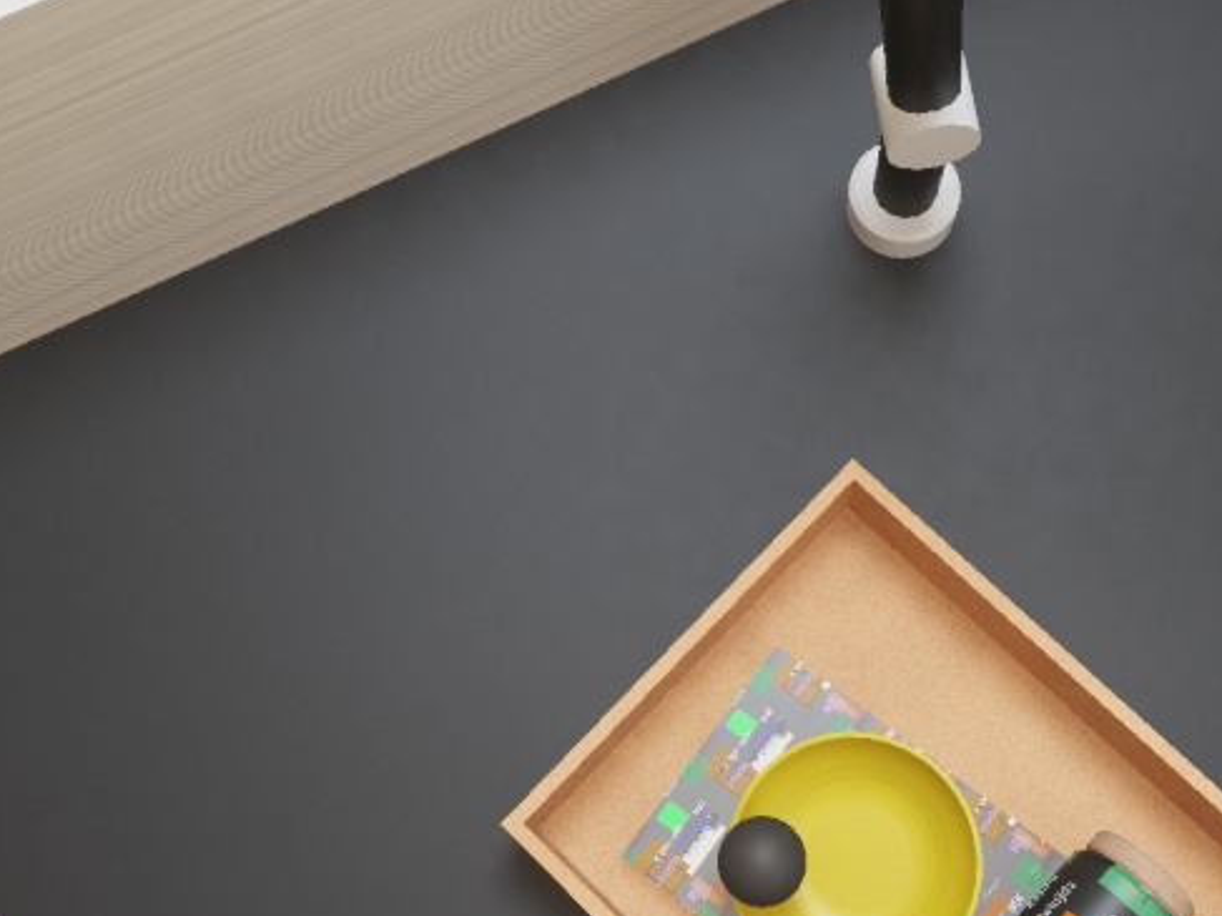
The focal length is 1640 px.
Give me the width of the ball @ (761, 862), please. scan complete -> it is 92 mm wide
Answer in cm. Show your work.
True size: about 9.2 cm (your figure)
No estimate is needed, so the answer is 9.2 cm.
